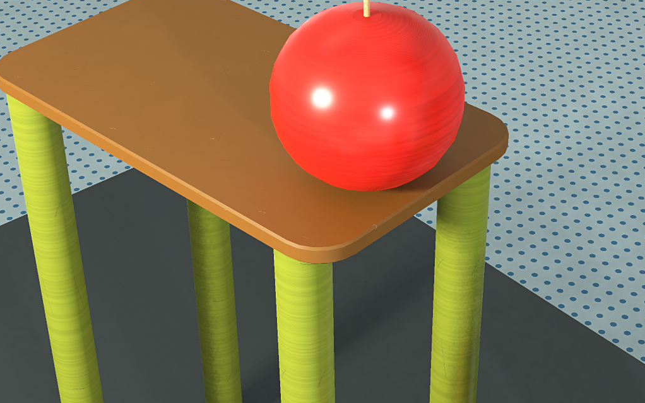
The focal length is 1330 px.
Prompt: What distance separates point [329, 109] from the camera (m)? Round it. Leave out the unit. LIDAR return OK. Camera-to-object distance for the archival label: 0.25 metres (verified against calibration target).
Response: 0.5

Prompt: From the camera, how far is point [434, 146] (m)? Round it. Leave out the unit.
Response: 0.51

